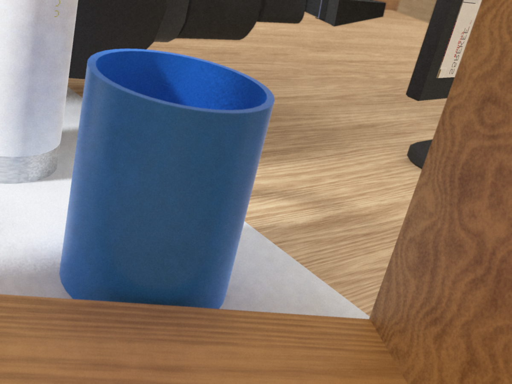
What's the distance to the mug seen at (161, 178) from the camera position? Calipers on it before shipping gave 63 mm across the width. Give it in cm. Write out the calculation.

True span ≈ 6.3 cm (as stated)
Edges: (73, 169), (251, 193)
Apparent span = √((251 - 73)² + (193 - 169)²) = 180 px
Focal length ≈ 700 px
Distance = focal length × true span / apparent span = 700 × 6.3 / 180 = 24.5 cm
